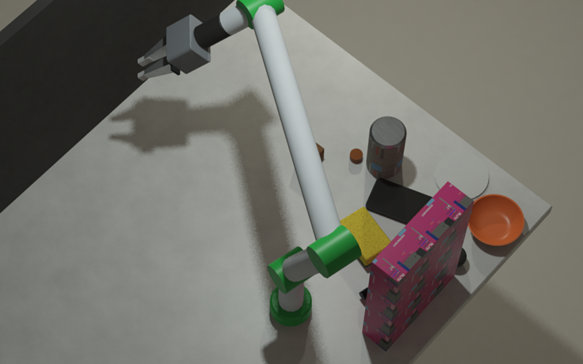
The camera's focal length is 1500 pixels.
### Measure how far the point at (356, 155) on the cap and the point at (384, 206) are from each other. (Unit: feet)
0.4 feet

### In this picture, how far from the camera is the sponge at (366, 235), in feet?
8.7 feet

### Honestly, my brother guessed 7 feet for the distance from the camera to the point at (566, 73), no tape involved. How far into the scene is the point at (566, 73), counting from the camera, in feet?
12.1 feet

